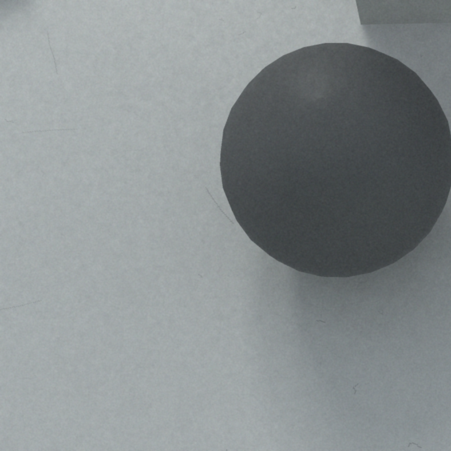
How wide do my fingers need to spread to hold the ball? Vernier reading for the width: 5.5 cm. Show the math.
Physical span ≈ 5.5 cm (your figure)
Answer: 5.5 cm
